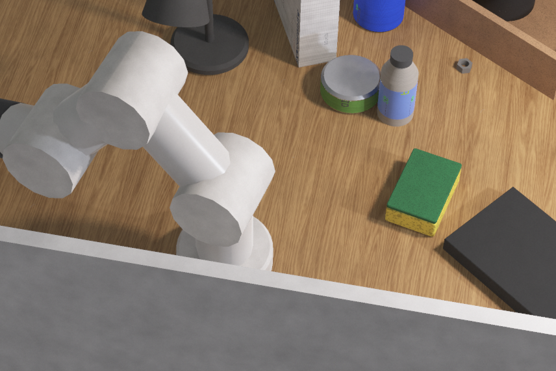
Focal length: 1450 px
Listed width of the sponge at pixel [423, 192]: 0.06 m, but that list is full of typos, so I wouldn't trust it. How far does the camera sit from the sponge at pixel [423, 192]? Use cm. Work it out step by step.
Physical span ≈ 7.0 cm
Edge pixels: (398, 180), (448, 203)
Span in the image = √((448 − 398)² + (203 − 180)²) = 55 px
Distance = focal length × physical span / span in the image = 1450 × 7.0 / 55 = 184.5 cm
